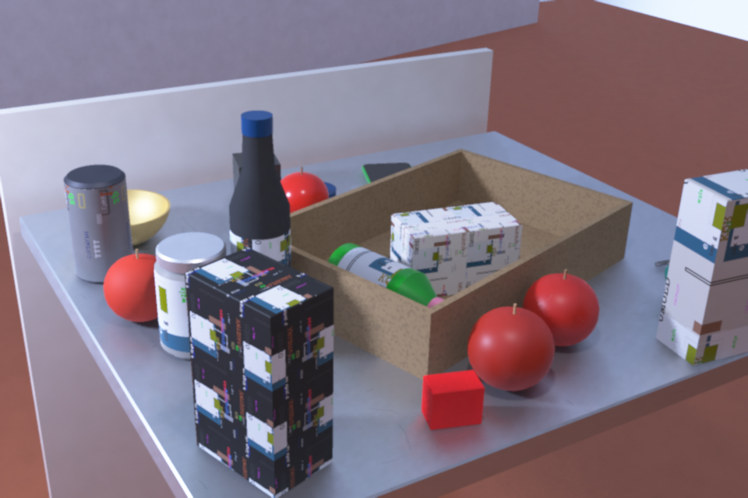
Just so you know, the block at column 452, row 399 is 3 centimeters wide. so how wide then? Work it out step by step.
True size ≈ 3.0 cm (given)
No estimate is needed, so the answer is 3.0 cm.
